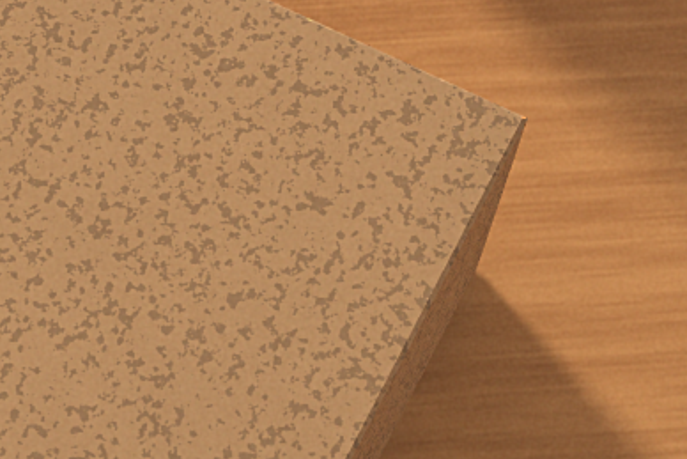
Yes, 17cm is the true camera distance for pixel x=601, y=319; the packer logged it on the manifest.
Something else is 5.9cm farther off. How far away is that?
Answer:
22.9cm.
